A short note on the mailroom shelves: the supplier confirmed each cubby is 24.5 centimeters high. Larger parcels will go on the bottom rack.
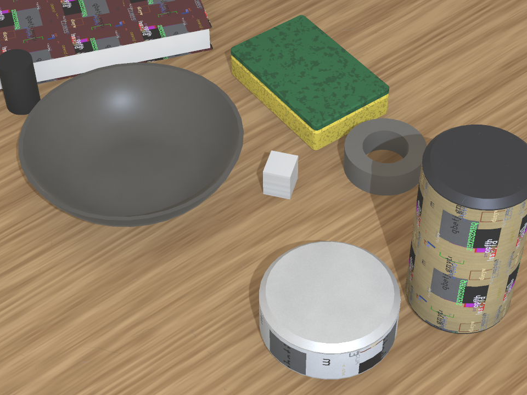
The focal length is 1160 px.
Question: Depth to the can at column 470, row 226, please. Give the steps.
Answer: Physical size ≈ 6.4 cm
Endpoints: (414, 221), (526, 237)
Size in the image = √((526 − 414)² + (237 − 221)²) = 113 px
Depth = focal length × physical size / size in the image = 1160 × 6.4 / 113 = 65.7 cm
